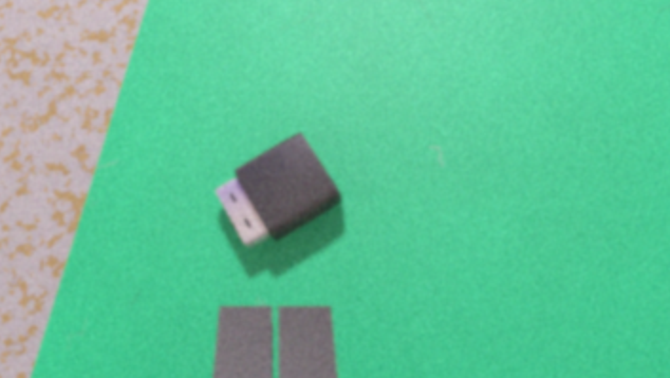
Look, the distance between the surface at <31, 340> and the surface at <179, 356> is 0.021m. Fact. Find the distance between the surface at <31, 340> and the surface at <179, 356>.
I get 0.021m.
